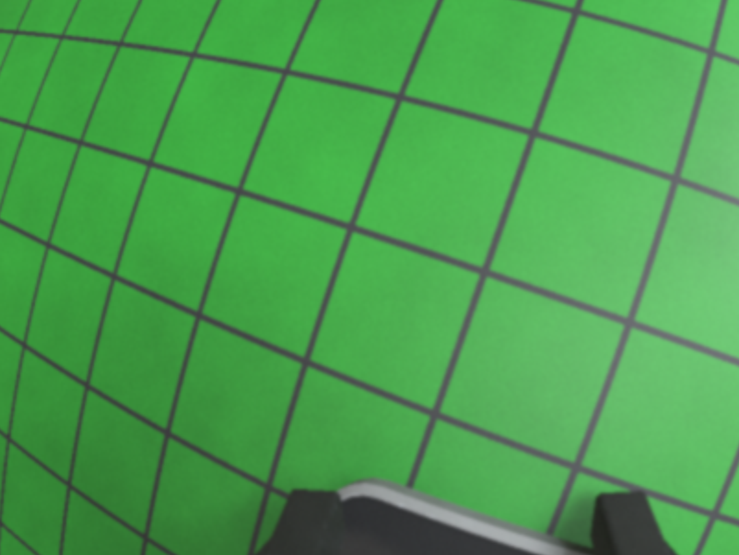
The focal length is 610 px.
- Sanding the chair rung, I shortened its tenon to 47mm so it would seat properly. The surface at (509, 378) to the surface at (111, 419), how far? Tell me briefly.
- Approximately 99mm.
